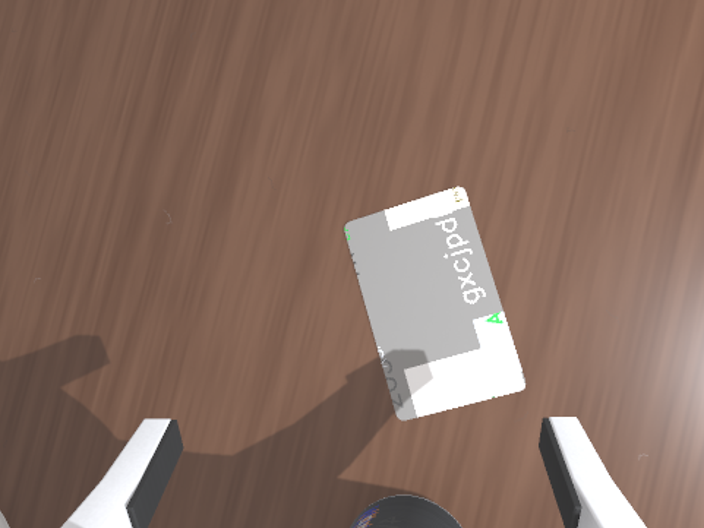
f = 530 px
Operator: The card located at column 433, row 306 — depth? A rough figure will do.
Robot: About 22 cm from the camera.
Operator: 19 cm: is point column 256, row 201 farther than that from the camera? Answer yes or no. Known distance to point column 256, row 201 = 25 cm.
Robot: Yes.
